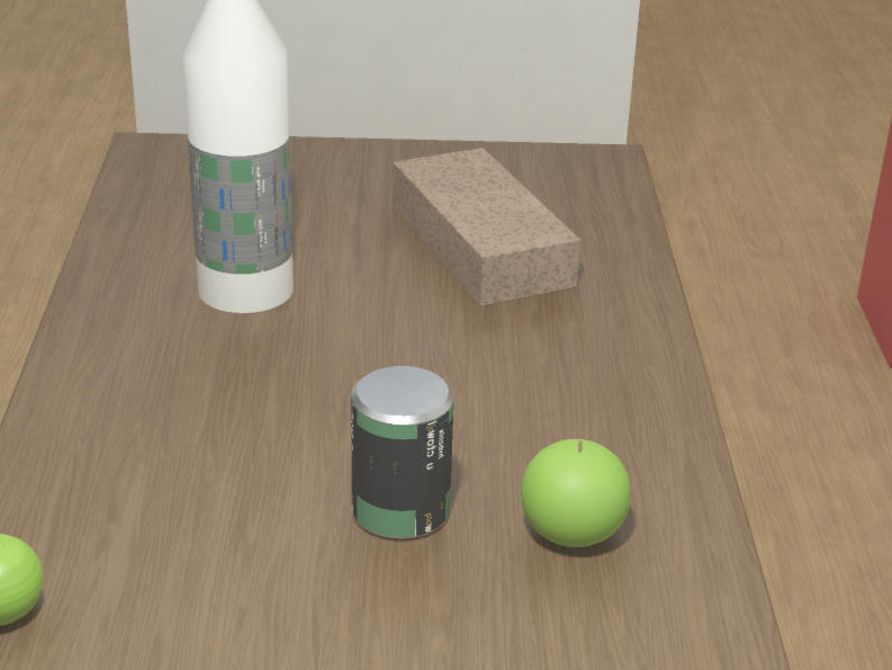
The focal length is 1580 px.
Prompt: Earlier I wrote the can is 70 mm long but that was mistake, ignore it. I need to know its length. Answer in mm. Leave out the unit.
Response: 126

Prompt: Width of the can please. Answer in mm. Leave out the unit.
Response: 72

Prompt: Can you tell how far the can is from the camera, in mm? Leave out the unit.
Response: 1122

